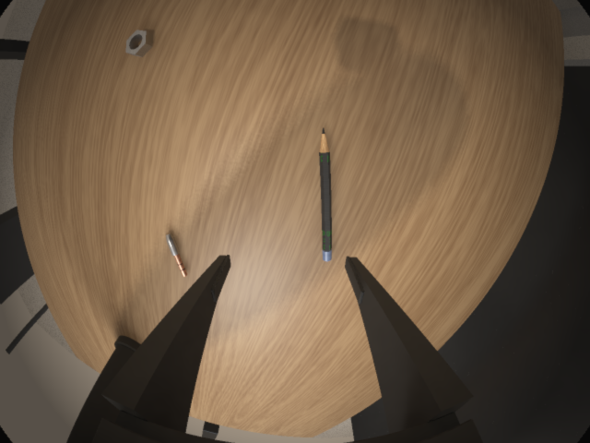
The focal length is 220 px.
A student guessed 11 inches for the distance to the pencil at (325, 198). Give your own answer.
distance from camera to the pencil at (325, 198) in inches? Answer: 7.6 inches.
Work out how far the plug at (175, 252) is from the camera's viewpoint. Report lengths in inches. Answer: 8.5 inches.
